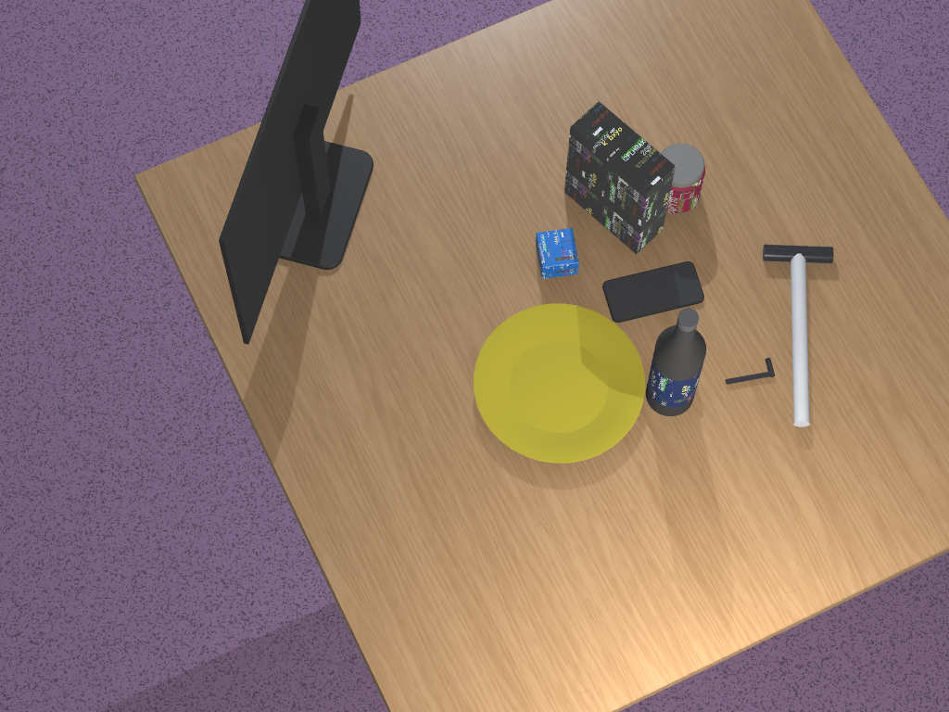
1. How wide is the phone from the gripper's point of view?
Edge to edge, the phone spans 0.07 m.
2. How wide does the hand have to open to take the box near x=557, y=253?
The true width of the box near x=557, y=253 is 0.06 m.
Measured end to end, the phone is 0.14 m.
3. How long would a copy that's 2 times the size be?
That would be 0.28 m.
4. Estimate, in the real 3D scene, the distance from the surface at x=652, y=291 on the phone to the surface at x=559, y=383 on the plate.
The direct distance between the surface at x=652, y=291 on the phone and the surface at x=559, y=383 on the plate works out to 0.2 m.
